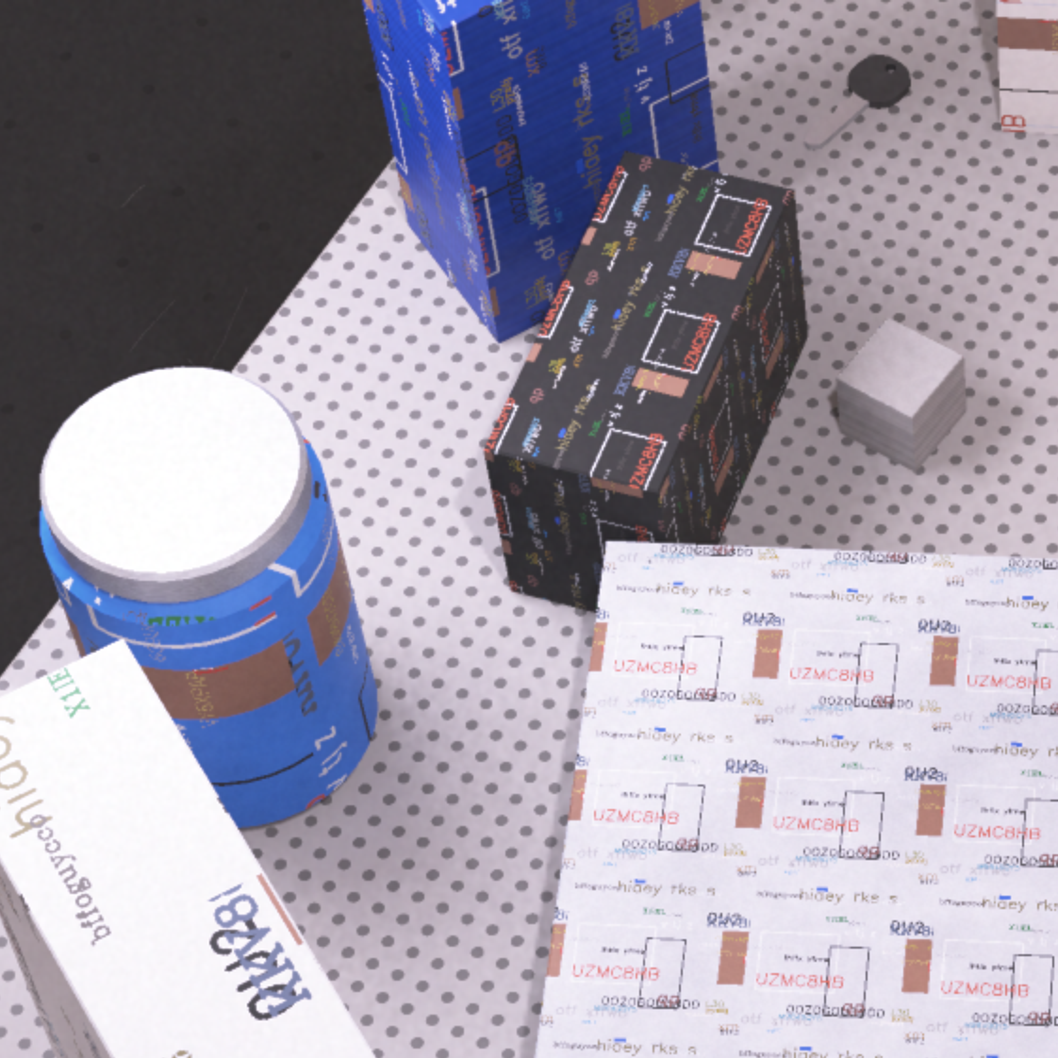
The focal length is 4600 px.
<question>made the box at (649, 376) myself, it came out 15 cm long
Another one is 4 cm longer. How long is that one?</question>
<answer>That would be 19 cm.</answer>
